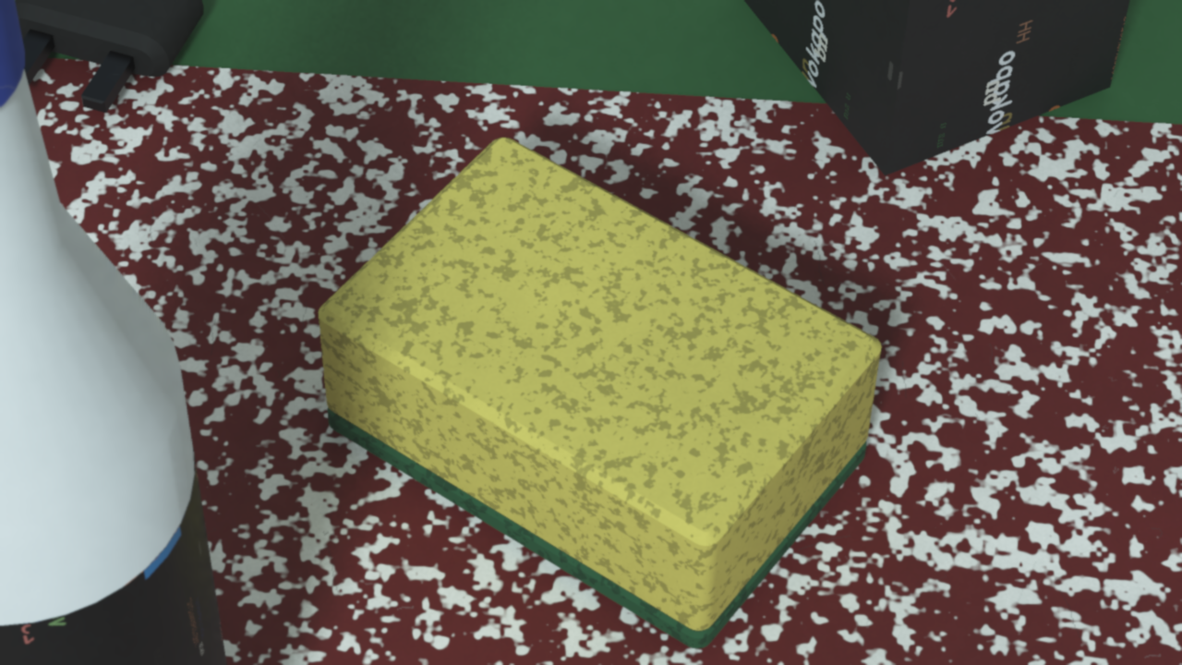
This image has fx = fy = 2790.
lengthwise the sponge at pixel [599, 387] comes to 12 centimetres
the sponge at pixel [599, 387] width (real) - 8.2 centimetres
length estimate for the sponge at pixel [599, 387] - 12 centimetres
